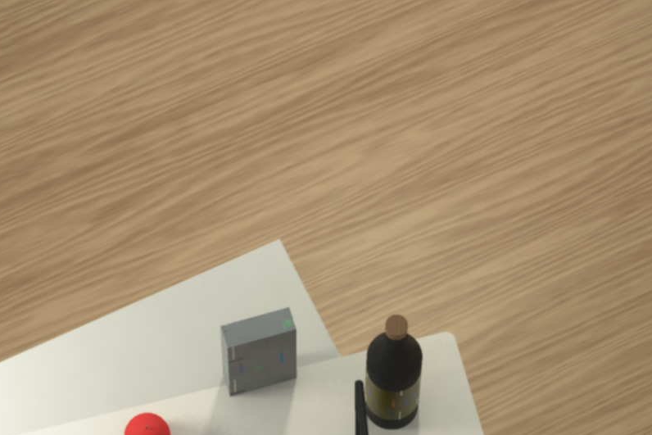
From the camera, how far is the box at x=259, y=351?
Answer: 4.82 m
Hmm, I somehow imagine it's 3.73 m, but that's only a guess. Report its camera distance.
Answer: 4.82 m
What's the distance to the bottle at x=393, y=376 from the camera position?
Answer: 4.75 m
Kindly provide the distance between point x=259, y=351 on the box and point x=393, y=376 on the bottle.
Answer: 0.2 m
